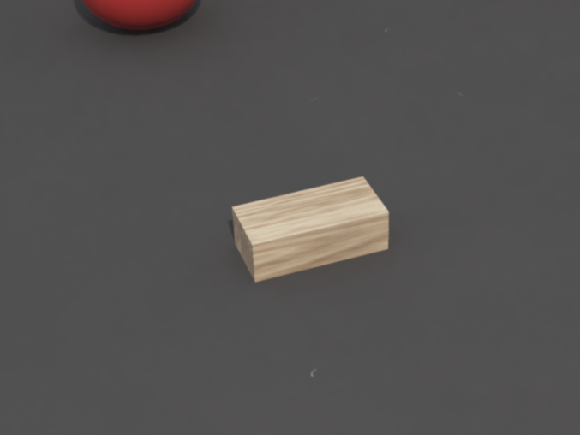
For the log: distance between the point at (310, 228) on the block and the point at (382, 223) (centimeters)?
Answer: 2.7 cm
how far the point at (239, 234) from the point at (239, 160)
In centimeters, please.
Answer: 6.3 cm
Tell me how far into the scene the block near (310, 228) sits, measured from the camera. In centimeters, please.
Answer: 40.1 cm
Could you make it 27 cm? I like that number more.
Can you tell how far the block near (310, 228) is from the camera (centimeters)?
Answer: 40.1 cm
